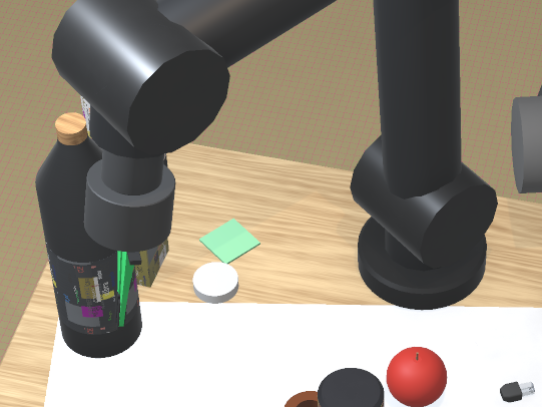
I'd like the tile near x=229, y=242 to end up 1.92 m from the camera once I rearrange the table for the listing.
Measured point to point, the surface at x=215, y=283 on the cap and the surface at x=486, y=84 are 1.43 m apart.
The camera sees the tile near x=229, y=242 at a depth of 2.29 m.
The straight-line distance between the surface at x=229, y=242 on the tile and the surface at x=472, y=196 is 0.31 m.
